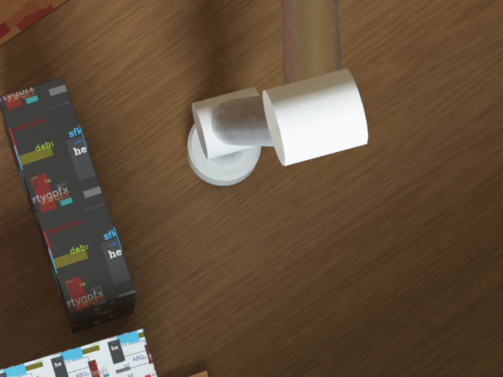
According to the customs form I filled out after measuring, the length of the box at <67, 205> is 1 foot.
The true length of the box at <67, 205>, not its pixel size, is 1 foot.
